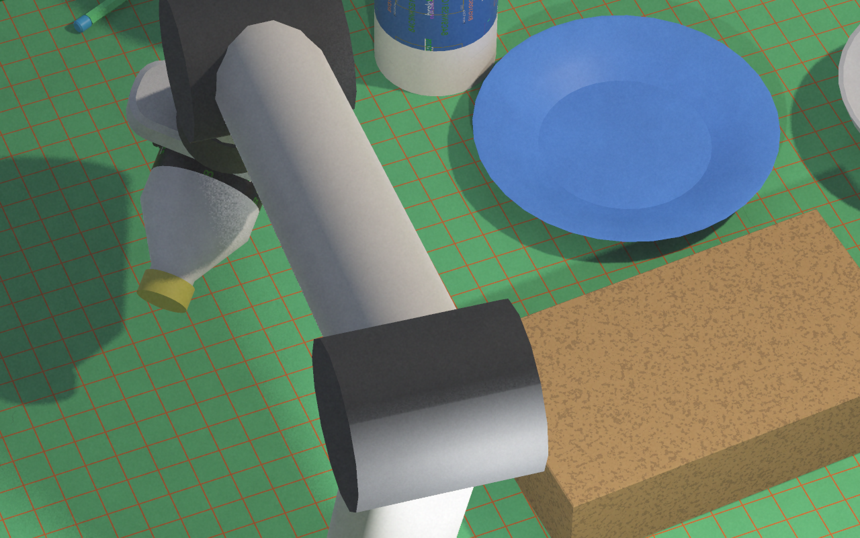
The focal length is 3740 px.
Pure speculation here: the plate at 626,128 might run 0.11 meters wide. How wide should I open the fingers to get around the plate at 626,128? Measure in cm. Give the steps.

Distance ≈ 226.3 cm
Edge pixels: (473, 128), (779, 128)
Span in pixels = 779 - 473 = 306 px
Real span = distance × span in pixels / focal length = 226.3 × 306 / 3740 = 18.5 cm
